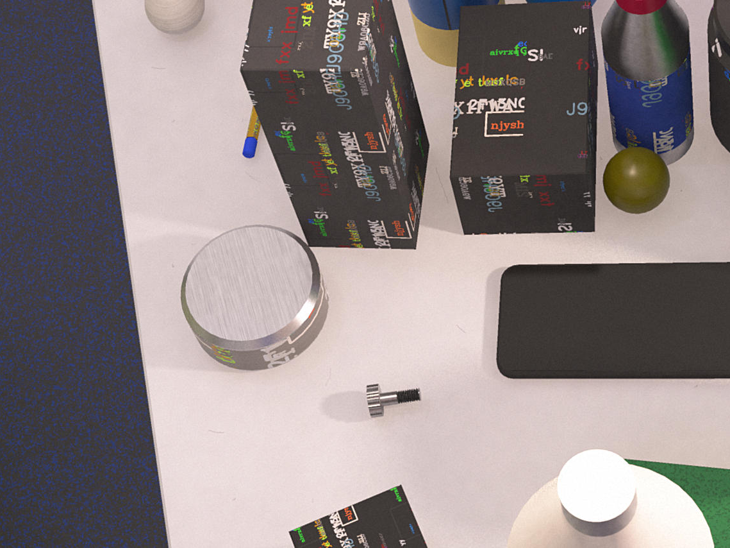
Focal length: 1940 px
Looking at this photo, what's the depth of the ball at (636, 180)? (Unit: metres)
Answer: 1.135
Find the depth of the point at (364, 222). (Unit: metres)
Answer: 1.159
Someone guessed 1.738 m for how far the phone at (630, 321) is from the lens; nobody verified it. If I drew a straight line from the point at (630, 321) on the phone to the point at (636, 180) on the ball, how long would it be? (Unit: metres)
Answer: 0.083
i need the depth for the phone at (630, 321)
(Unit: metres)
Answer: 1.123
